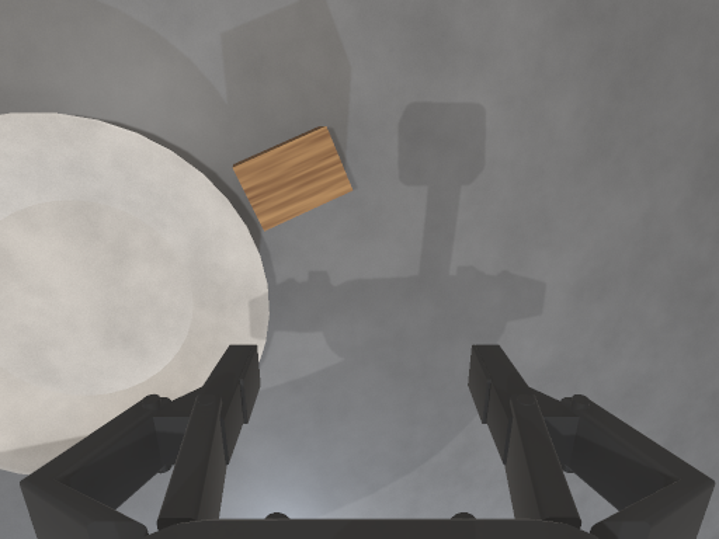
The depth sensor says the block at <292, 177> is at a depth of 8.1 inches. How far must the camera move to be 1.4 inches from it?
That would be 6.7 inches.
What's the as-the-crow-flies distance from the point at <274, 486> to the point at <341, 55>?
It comes to 9.2 inches.
